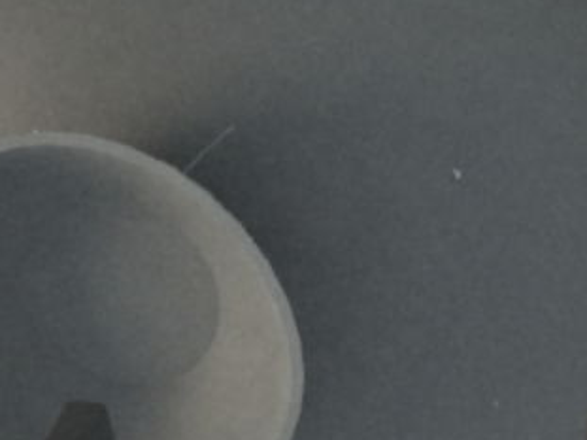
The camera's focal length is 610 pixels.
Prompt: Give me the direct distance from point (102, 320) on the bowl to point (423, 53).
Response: 130 millimetres.

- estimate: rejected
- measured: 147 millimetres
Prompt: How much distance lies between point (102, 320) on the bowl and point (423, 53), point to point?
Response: 147 millimetres.

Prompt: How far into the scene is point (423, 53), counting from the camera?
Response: 181 millimetres.

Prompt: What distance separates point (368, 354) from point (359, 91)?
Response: 95 millimetres.

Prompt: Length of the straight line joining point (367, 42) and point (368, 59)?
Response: 5 millimetres.

